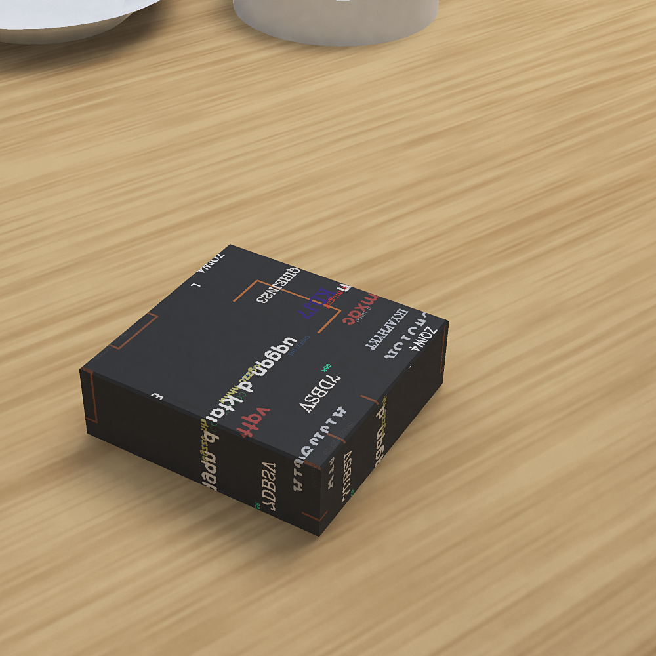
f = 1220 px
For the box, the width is 0.088 m.
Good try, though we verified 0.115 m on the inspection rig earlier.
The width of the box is 0.115 m.
